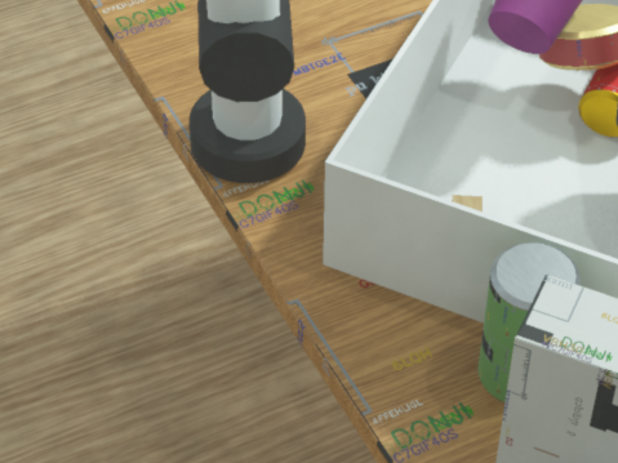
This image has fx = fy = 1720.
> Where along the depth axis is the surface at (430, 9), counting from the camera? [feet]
4.7
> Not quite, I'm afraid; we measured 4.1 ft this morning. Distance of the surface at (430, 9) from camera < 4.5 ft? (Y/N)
Y
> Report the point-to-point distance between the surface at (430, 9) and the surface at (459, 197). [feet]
0.5
